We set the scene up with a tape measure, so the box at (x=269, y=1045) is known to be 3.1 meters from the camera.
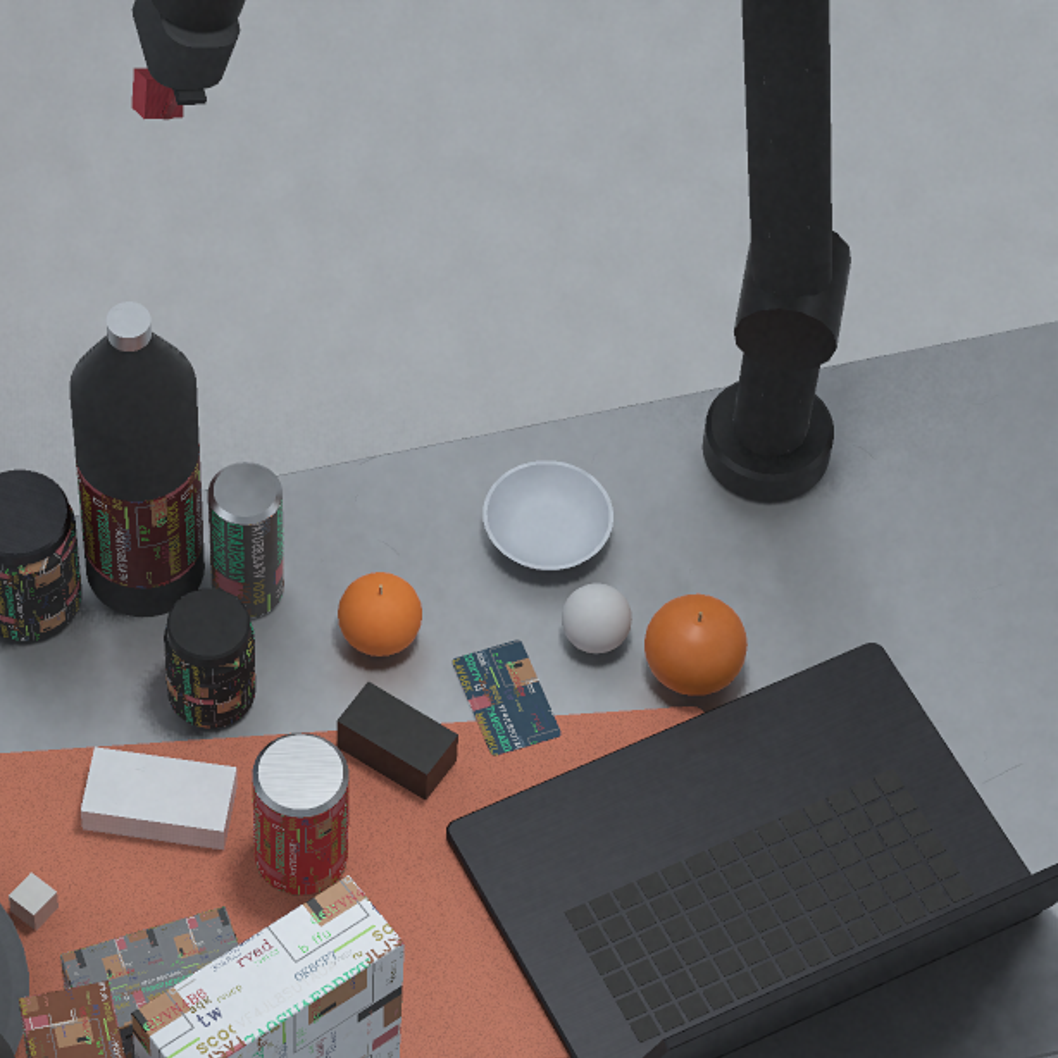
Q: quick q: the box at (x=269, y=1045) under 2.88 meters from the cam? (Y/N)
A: N
